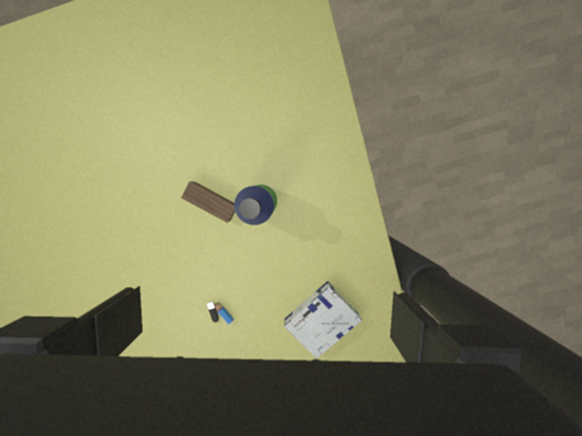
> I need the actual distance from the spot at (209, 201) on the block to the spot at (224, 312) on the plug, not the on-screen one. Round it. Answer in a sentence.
A string stretched from the spot at (209, 201) on the block to the spot at (224, 312) on the plug would measure 23 centimetres.
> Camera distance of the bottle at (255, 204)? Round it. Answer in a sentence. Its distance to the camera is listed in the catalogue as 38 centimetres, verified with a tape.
Seen from the camera, the bottle at (255, 204) lies at a depth of 38 centimetres.
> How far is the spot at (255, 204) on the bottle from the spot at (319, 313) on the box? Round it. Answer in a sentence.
Measured in 3D, the distance from the spot at (255, 204) on the bottle to the spot at (319, 313) on the box is 28 centimetres.
